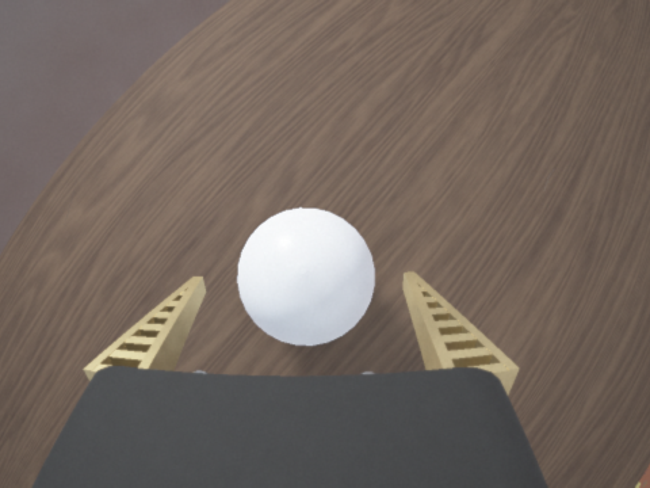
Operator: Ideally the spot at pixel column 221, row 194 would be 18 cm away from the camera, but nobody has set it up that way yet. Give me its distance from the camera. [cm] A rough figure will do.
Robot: Roughly 22 cm.
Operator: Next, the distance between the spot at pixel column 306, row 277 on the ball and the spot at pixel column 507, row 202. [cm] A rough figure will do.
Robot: I'd say 15 cm.
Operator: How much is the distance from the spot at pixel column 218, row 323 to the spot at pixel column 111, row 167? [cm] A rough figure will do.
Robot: 14 cm
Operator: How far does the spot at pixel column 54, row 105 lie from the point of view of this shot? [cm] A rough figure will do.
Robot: Somewhere near 44 cm.
